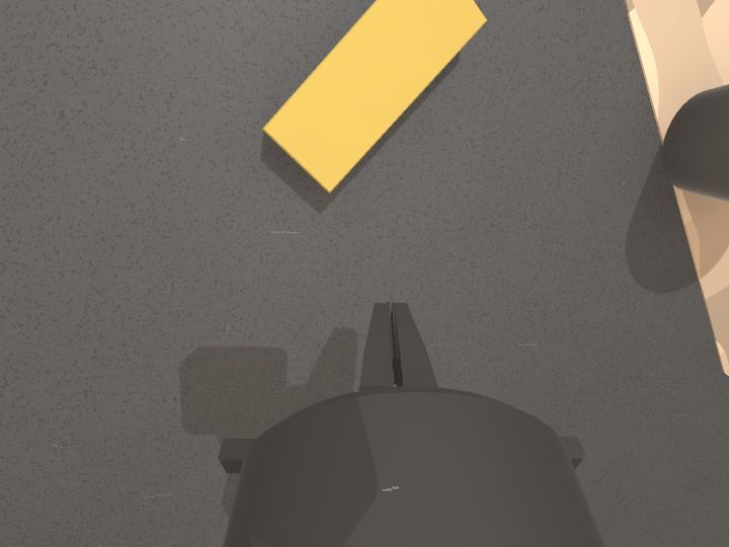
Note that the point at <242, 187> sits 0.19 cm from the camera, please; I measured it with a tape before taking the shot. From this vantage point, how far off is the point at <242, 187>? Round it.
Roughly 0.19 meters. The 0.19 cm figure must have the wrong number or unit.
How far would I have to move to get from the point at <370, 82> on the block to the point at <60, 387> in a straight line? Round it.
approx. 0.21 meters
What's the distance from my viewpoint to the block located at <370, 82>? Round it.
approx. 0.16 meters
